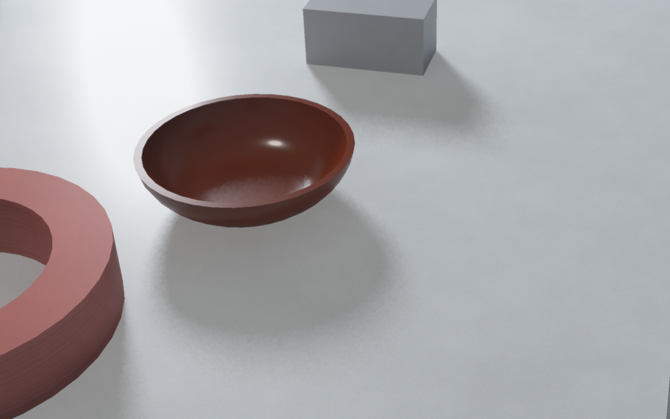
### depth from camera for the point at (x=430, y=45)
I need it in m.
It's roughly 0.49 m from the lens.

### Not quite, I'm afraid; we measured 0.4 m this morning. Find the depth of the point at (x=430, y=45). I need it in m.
0.4 m.

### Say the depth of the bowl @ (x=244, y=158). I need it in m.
0.344 m from the camera.

